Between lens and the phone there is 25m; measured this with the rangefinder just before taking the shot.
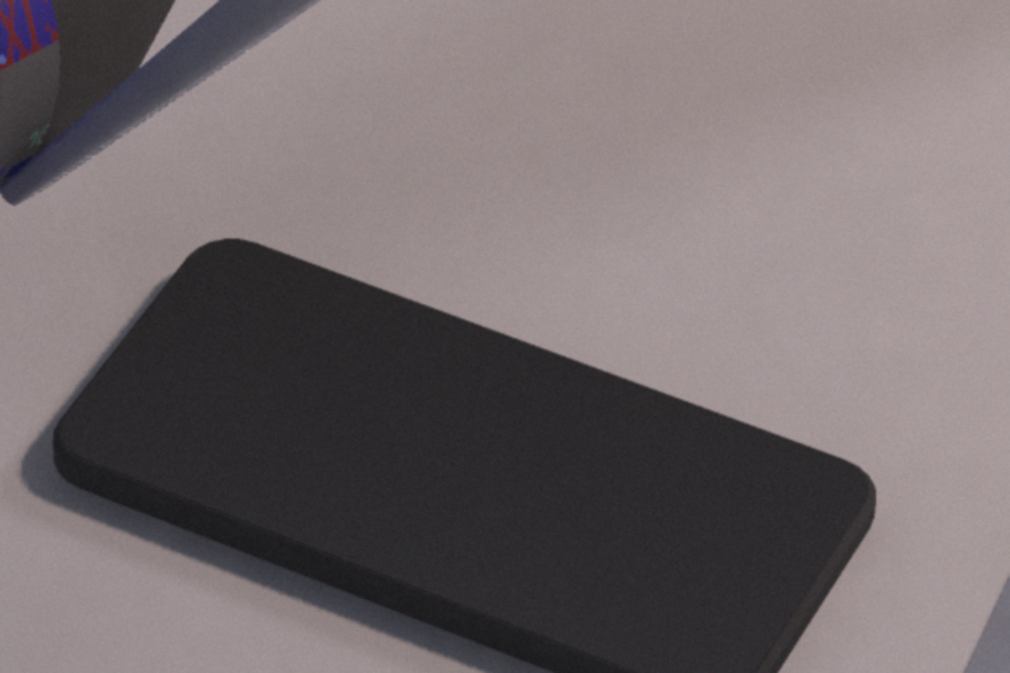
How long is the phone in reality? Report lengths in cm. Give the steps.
25m can't be right, so I'll go by the picture.
Depth ≈ 113.8 cm
Endpoints: (121, 341), (816, 611)
Size in pixels = √((816 - 121)² + (611 - 341)²) = 746 px
Focal length ≈ 5760 px
Physical size = depth × size in pixels / focal length = 113.8 × 746 / 5760 = 14.7 cm
